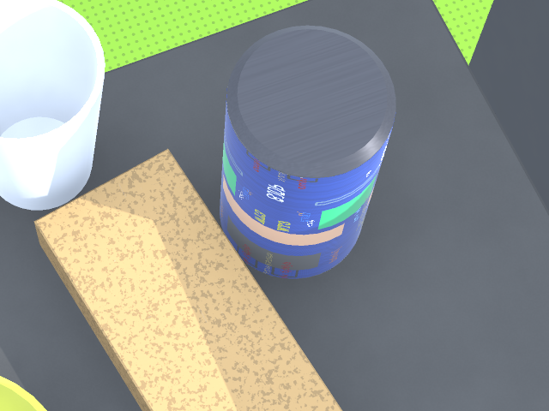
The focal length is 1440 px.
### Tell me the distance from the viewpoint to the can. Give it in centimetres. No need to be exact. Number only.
54

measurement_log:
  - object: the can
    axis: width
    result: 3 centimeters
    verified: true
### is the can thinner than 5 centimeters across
yes

